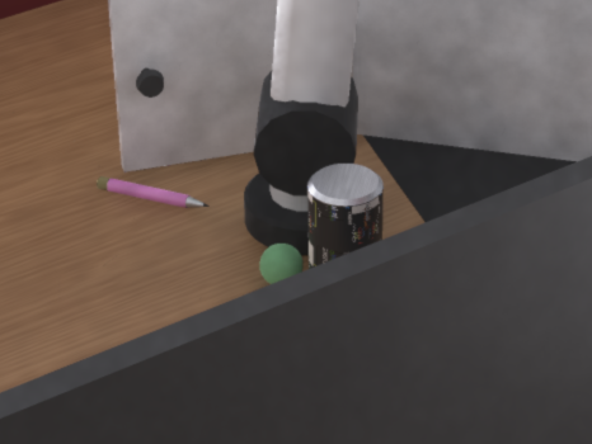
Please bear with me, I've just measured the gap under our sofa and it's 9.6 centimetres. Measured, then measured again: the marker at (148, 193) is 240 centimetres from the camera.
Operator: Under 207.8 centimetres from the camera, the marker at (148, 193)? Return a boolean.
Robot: false
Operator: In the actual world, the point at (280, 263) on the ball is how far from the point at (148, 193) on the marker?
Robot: approx. 26 centimetres
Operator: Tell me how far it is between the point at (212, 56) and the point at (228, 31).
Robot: approx. 3.9 centimetres
